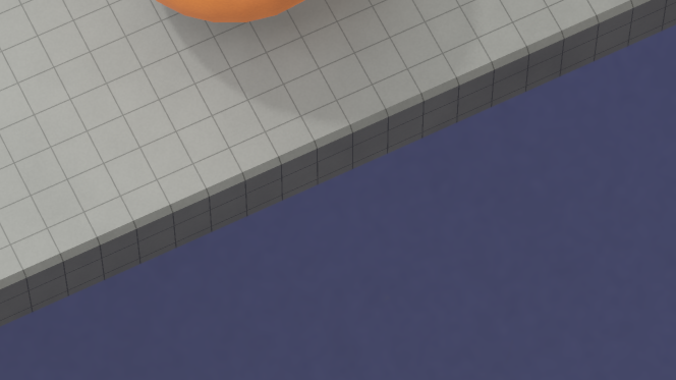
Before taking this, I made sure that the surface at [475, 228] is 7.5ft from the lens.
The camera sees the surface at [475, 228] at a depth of 7.5ft.
